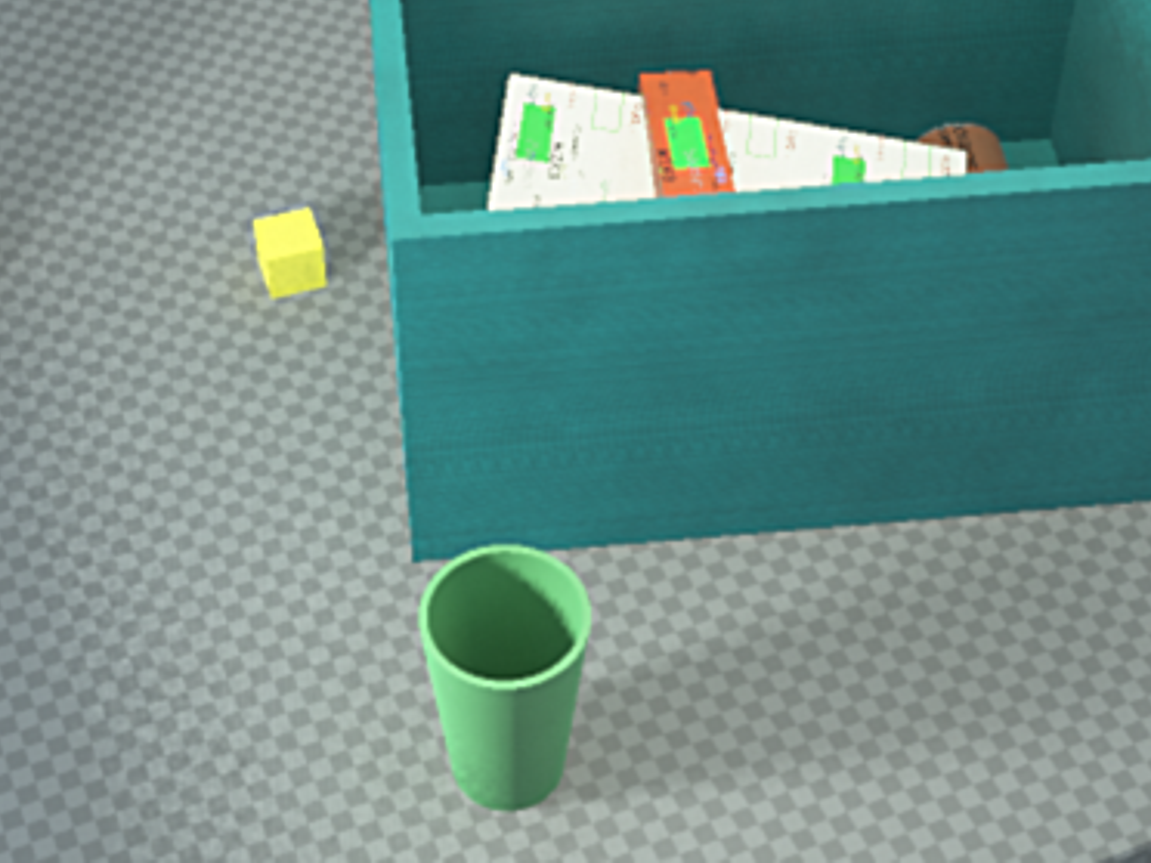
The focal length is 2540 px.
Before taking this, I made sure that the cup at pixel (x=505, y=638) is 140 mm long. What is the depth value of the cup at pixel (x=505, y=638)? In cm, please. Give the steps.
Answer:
Real size ≈ 14.0 cm (your figure)
Edges: (504, 545), (504, 808)
Apparent size = 808 − 545 = 263 px
Depth = focal length × real size / apparent size = 2540 × 14.0 / 263 = 135.2 cm
